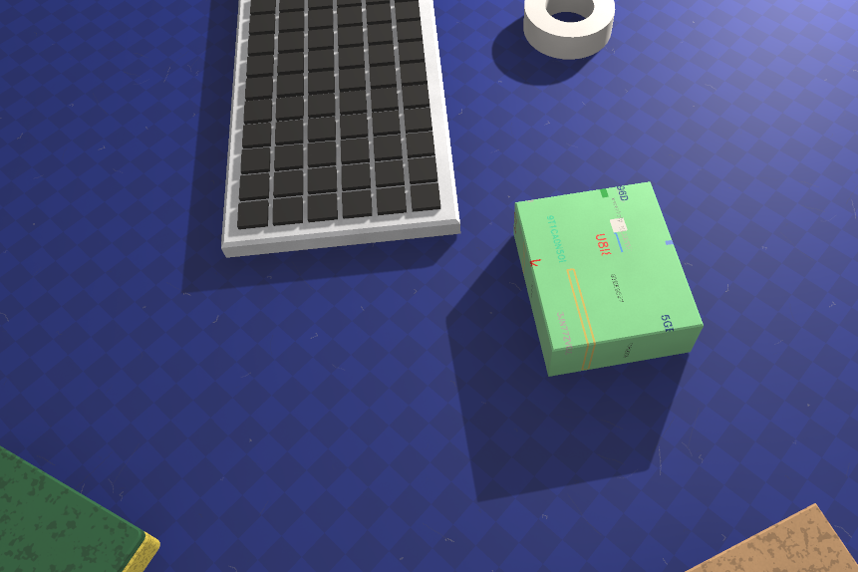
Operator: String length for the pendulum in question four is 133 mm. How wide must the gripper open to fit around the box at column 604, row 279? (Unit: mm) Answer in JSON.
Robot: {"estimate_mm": 77}
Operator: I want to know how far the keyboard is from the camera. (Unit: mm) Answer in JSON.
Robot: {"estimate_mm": 485}
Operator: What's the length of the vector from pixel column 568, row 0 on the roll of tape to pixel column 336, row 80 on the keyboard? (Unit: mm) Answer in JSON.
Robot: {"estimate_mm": 167}
